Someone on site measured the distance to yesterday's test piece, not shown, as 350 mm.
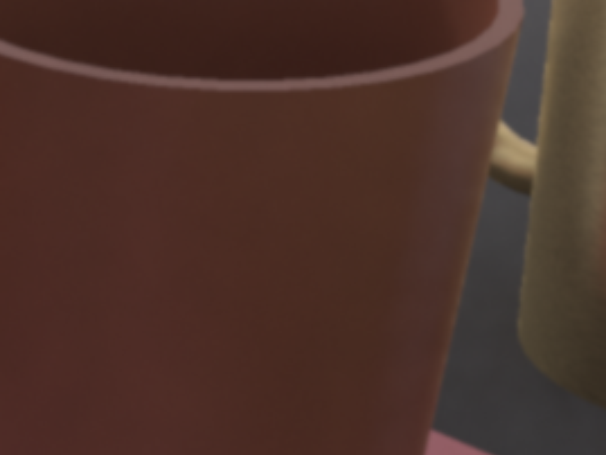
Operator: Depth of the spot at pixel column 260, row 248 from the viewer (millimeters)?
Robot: 300 mm
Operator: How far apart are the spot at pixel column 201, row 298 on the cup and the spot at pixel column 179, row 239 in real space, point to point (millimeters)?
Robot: 8 mm
